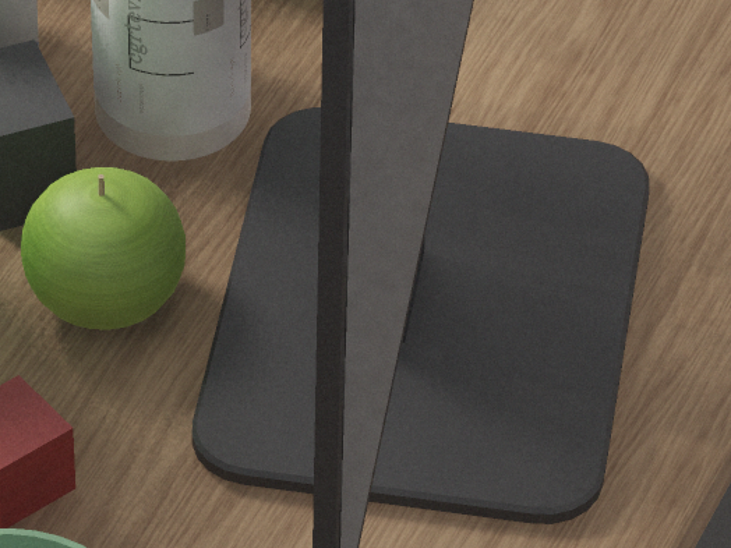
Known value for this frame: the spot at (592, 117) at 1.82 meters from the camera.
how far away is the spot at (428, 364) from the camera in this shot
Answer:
approximately 1.7 meters
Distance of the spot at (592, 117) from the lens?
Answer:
1.82 meters
